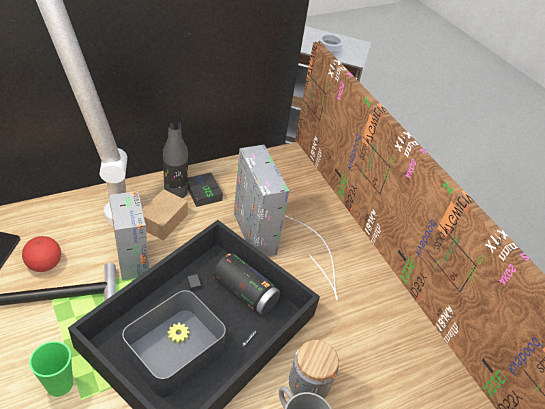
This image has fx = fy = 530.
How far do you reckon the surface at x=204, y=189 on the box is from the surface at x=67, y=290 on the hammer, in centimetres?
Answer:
Approx. 41.9 cm
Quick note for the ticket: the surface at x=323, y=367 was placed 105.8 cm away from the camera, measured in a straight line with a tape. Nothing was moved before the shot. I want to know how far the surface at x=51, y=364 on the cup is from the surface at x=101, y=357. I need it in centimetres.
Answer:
Approx. 11.1 cm
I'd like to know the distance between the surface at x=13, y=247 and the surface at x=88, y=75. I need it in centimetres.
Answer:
Approx. 49.1 cm
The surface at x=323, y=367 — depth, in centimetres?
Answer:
105.8 cm
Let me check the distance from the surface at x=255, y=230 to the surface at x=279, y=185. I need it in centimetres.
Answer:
Approx. 14.7 cm
